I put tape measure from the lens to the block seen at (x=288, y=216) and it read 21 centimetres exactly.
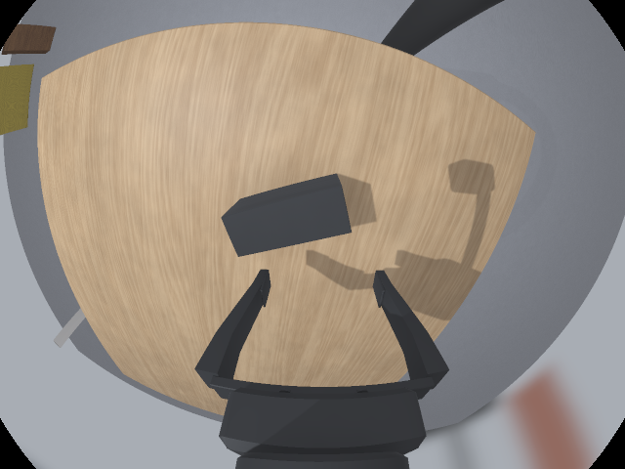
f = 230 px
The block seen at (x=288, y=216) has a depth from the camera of 21 centimetres.
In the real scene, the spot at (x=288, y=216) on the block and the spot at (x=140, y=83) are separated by 29 centimetres, point to point.
